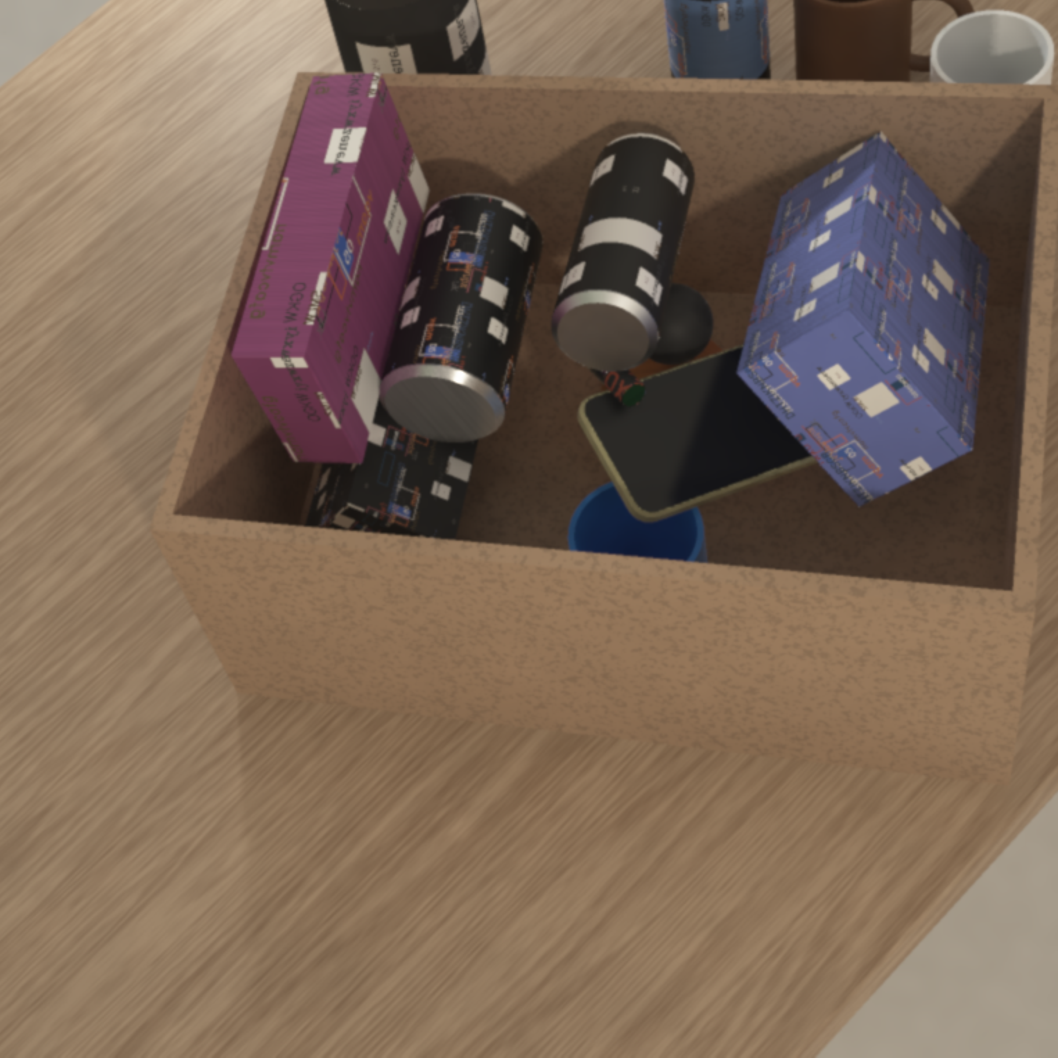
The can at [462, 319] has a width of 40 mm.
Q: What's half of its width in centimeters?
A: 2
